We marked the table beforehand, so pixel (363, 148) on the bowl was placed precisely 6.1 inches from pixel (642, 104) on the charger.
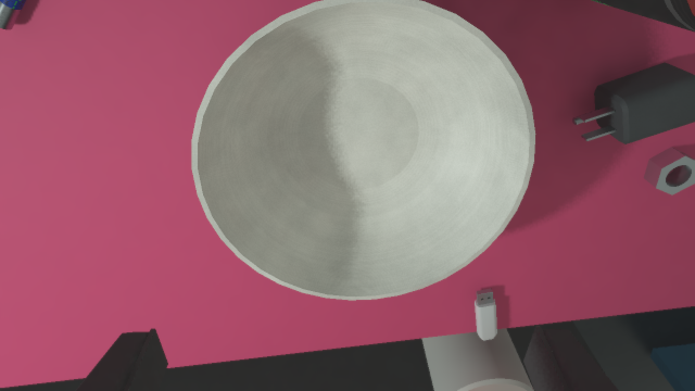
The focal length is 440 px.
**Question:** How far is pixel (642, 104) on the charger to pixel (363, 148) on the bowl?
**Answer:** 6.1 inches.

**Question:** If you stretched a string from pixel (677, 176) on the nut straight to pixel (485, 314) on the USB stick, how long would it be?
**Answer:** 6.5 inches.

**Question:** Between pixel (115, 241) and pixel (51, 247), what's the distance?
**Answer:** 1.8 inches.

